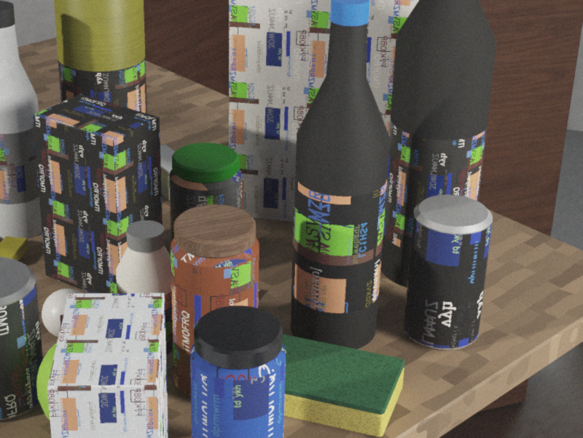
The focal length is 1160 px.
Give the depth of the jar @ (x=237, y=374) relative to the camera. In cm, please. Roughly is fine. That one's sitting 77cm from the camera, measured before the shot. 77cm
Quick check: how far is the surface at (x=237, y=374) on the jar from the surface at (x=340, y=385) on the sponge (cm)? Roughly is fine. 16cm
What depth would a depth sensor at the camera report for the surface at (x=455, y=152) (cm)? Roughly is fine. 102cm
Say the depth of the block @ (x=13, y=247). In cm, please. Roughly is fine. 111cm
